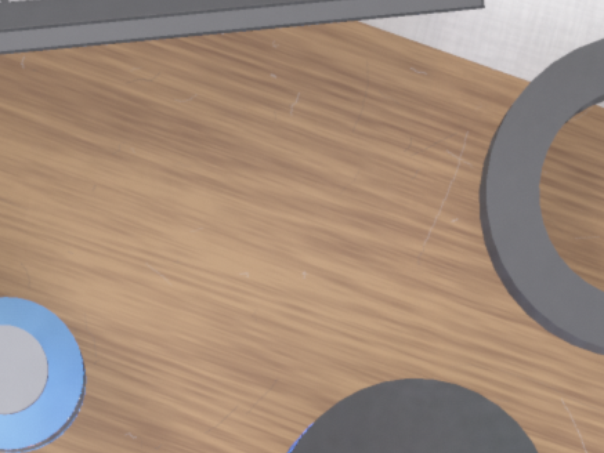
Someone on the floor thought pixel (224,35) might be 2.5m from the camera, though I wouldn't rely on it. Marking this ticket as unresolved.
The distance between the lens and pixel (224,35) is 2m.
